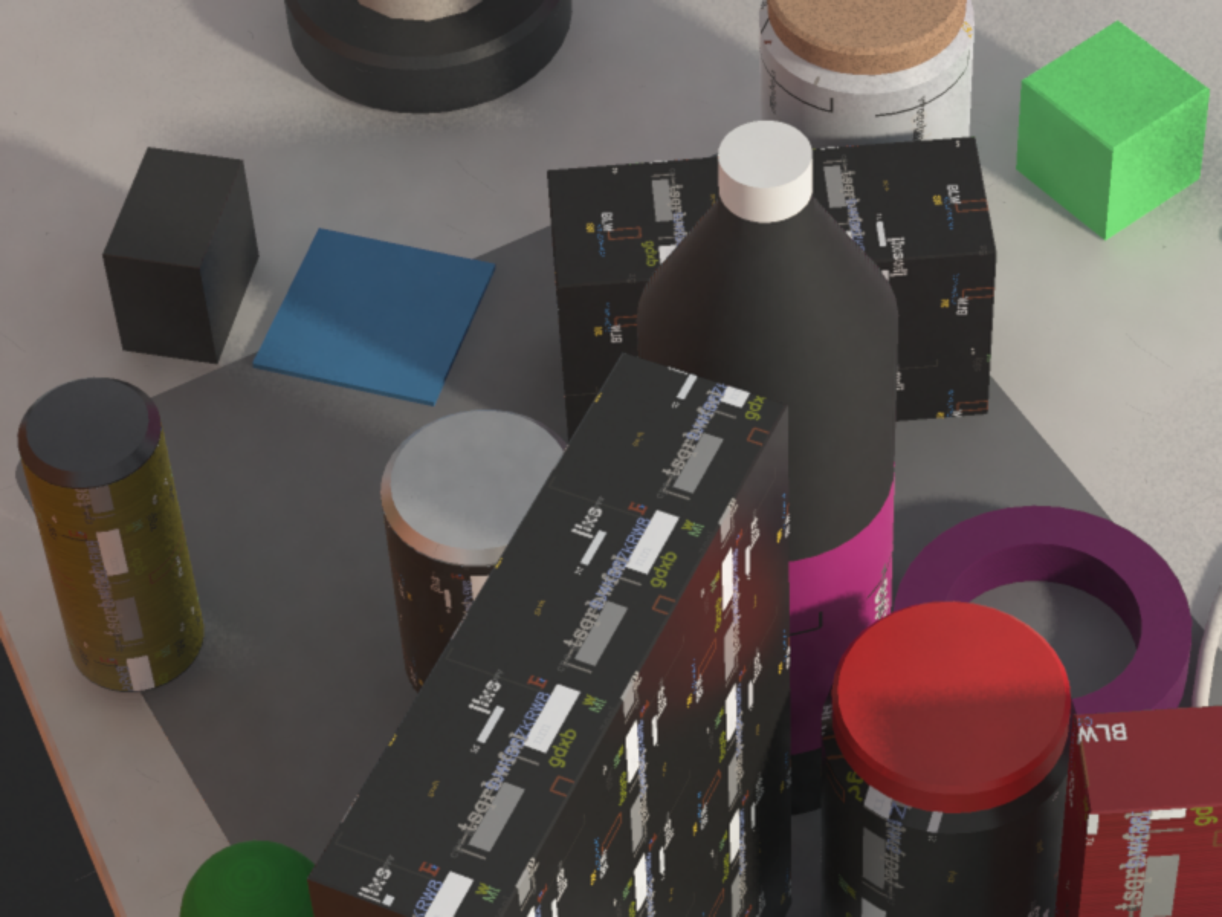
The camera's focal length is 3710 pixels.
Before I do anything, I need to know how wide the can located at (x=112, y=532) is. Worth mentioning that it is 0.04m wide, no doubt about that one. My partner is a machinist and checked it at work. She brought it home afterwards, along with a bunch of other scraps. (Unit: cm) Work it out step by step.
Actual span ≈ 4.0 cm (given)
No estimate is needed, so the answer is 4.0 cm.
